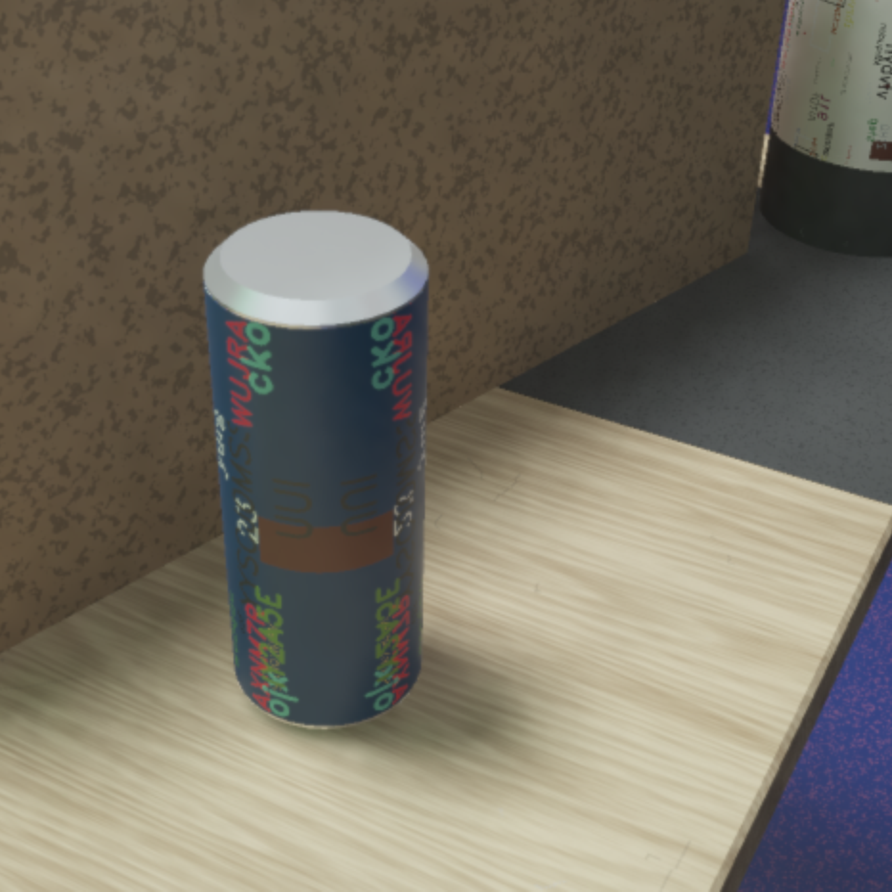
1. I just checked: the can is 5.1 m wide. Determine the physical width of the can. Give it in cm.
It looks closer to 5.1 centimetres, so I'd double-check that 5.1 m.
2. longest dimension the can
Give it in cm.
~13.8 centimetres.
